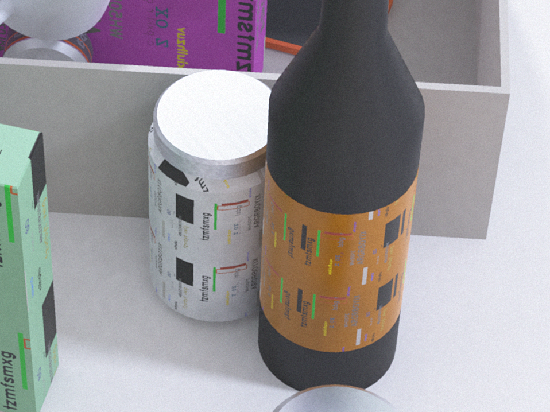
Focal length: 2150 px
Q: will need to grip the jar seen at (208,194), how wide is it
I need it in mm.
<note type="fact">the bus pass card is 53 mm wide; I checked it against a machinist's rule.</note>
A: About 64 mm across.
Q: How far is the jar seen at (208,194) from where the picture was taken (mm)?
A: 1102 mm or so.
